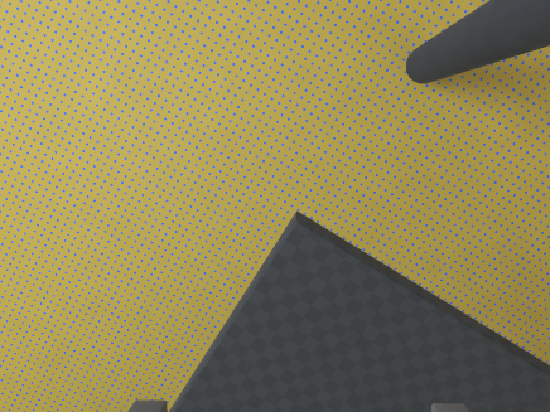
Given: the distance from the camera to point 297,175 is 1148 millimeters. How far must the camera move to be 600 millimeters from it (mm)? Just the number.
548
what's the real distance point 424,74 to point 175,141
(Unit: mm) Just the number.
634
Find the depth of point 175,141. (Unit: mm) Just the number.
1153
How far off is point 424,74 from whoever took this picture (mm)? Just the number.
967
